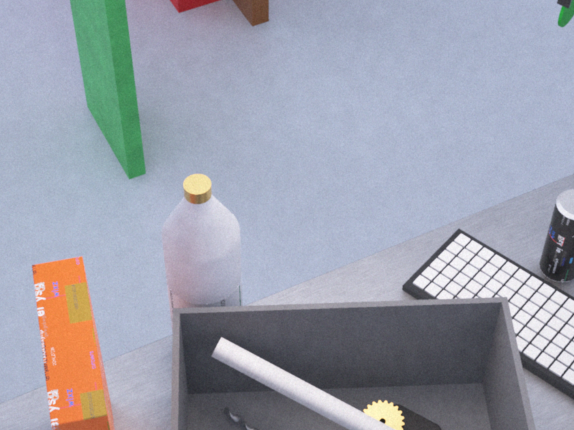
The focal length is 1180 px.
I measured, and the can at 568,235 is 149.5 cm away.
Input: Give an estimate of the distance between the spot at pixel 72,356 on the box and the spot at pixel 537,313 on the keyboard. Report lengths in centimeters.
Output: 64.7
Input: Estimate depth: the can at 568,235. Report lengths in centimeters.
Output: 149.5
